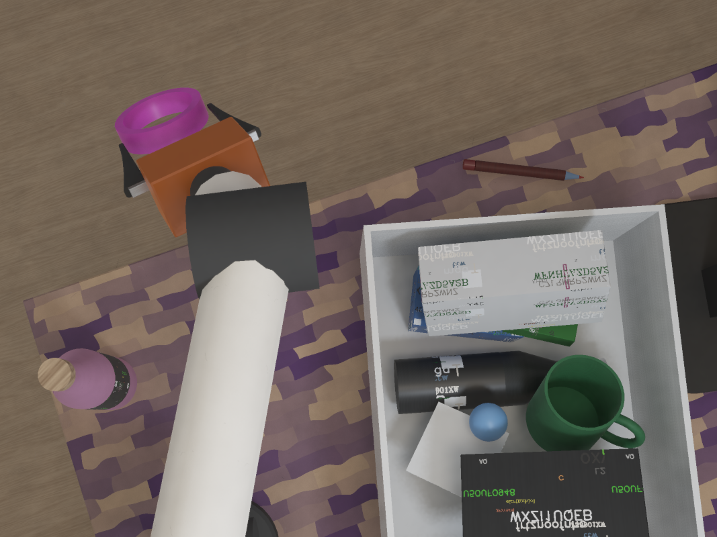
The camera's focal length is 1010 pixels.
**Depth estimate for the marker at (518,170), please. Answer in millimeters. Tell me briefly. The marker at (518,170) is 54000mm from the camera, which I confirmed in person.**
It looks closer to 1174mm, so I'd double-check that 54000mm.

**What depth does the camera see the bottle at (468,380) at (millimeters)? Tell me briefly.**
About 1086mm.

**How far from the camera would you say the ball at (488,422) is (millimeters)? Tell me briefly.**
Its depth is about 1032mm.

